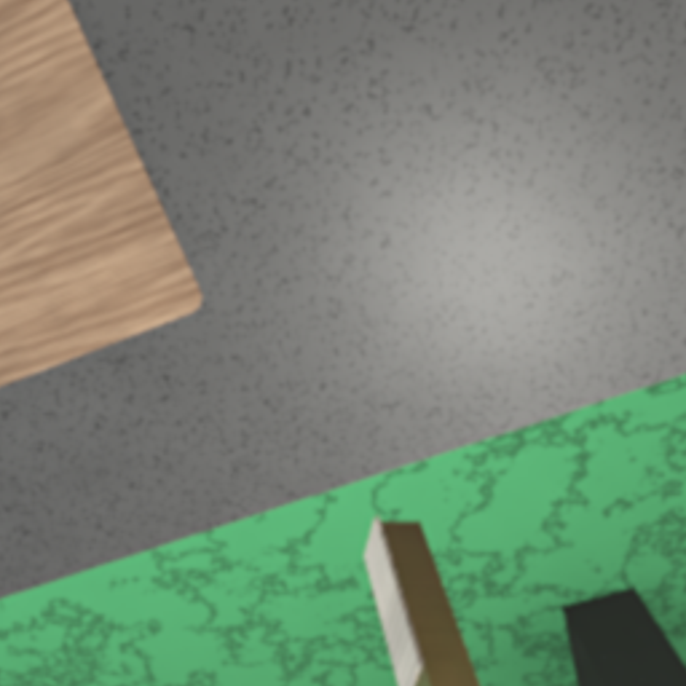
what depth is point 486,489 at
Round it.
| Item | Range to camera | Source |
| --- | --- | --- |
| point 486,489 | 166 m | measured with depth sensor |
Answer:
I think there's been a mix-up: it looks like 166 cm, not 166 m.
